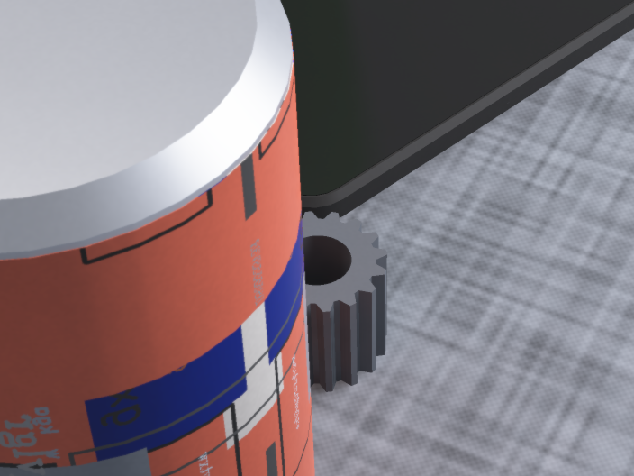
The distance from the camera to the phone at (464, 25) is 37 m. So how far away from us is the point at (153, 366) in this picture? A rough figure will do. 19 cm
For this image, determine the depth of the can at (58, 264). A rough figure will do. 17 cm
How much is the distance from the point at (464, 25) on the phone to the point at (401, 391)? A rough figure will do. 10 cm
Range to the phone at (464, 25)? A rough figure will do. It looks closer to 37 cm, so I'd double-check that 37 m.
